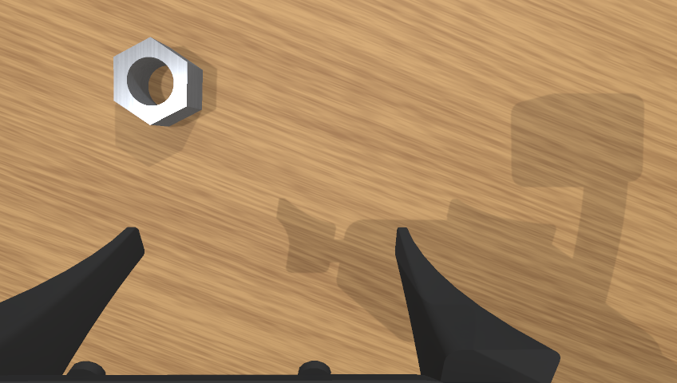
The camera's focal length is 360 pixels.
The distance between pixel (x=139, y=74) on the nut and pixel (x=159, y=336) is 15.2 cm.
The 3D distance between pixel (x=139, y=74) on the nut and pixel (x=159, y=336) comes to 15.2 cm.
